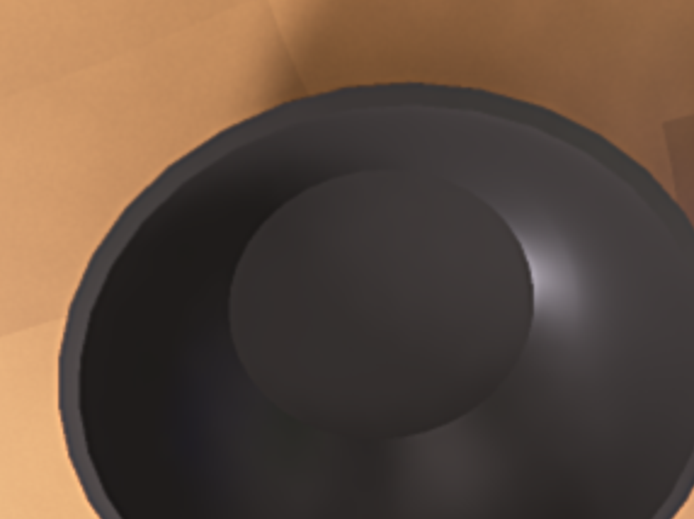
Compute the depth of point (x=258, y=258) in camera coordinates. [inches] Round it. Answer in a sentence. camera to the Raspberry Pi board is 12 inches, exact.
The depth is 8 inches.
